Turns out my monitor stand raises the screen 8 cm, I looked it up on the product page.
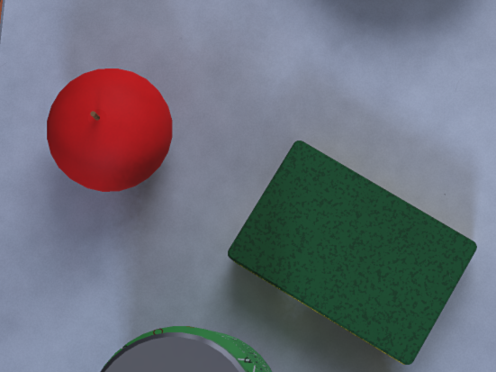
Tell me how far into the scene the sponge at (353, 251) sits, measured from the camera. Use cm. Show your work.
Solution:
Physical size ≈ 7.1 cm
Edges: (317, 311), (389, 192)
Apparent size = √((389 − 317)² + (311 − 192)²) = 139 px
Focal length ≈ 1160 px
Depth = focal length × physical size ÷ apparent size = 1160 × 7.1 ÷ 139 = 59.3 cm
